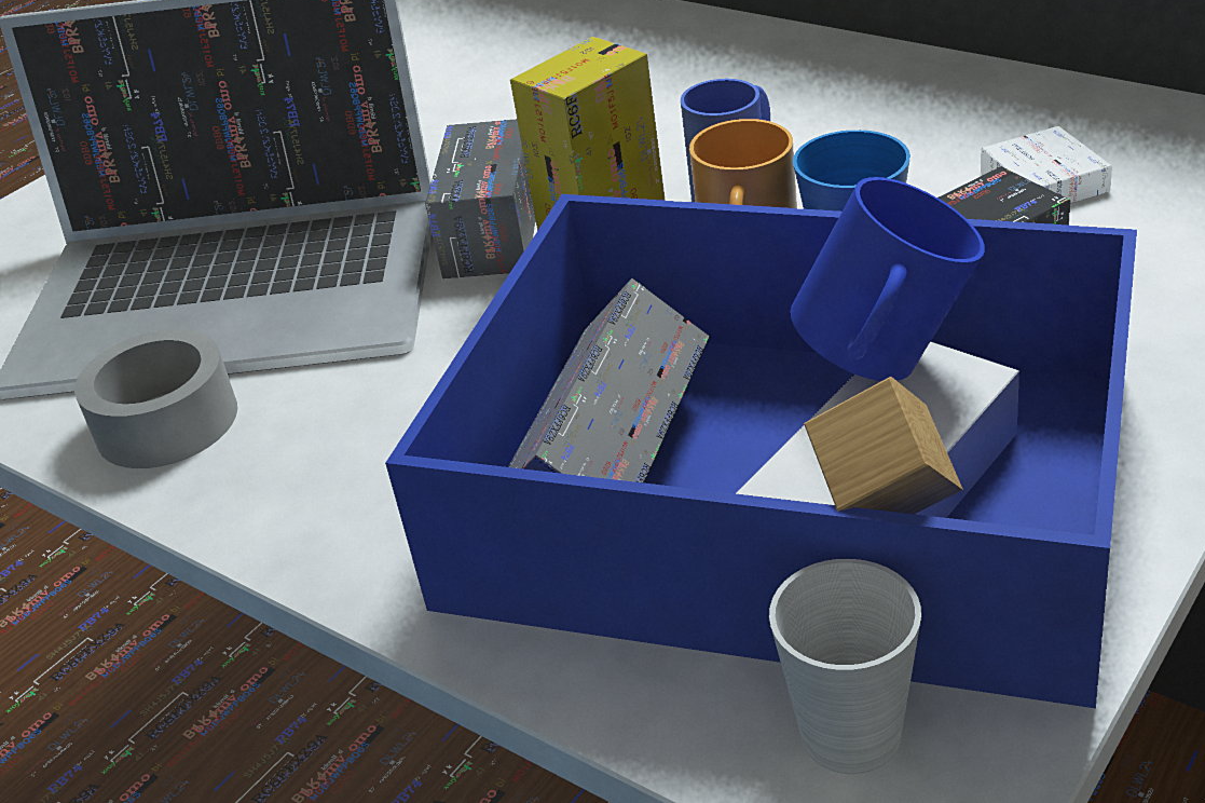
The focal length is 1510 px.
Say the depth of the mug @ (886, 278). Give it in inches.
about 36 inches
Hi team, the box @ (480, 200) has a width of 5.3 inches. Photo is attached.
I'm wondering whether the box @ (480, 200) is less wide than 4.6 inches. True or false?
false
